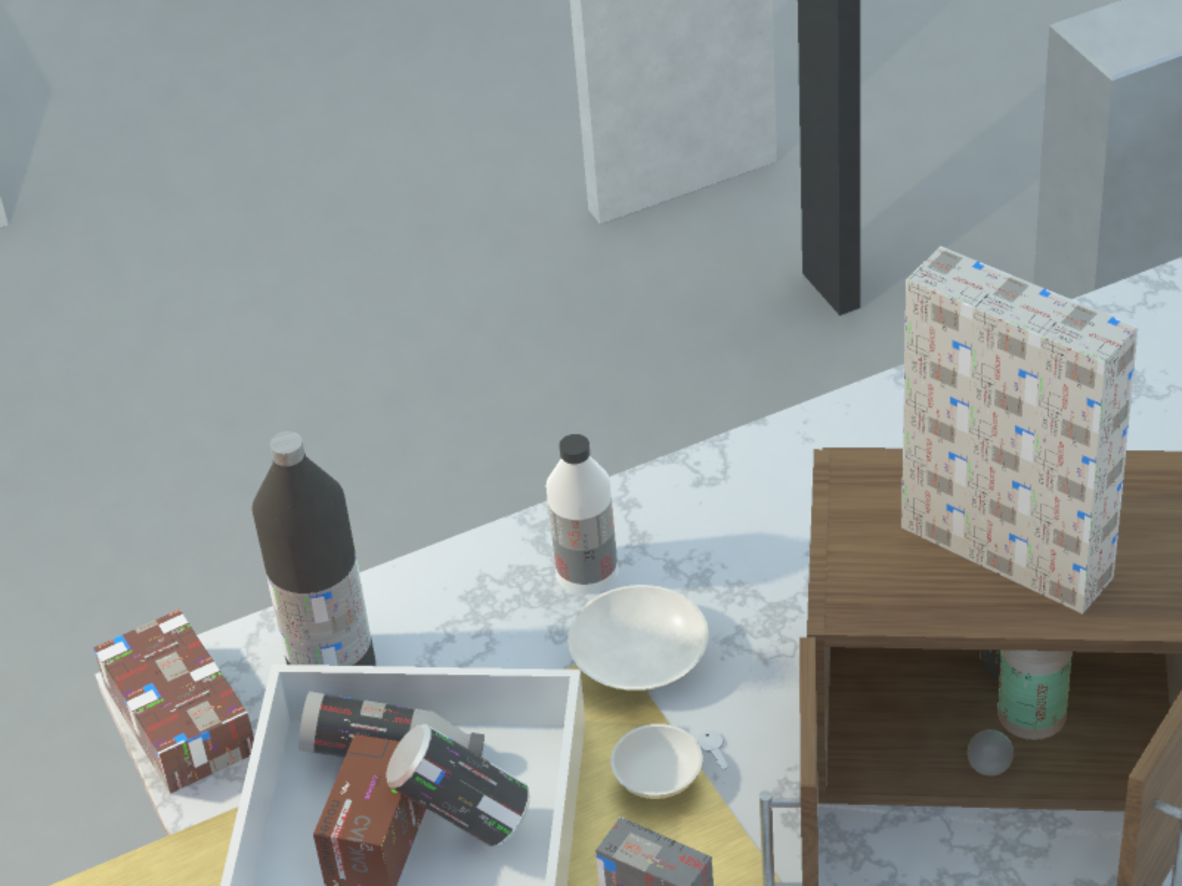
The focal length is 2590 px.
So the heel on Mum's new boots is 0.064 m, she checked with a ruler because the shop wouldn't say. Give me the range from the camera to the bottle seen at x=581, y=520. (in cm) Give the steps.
Real size ≈ 6.2 cm
Edge pixels: (550, 517), (612, 511)
Apparent size = √((612 - 550)² + (517 - 511)²) = 62 px
Depth = focal length × real size / apparent size = 2590 × 6.2 / 62 = 259.0 cm
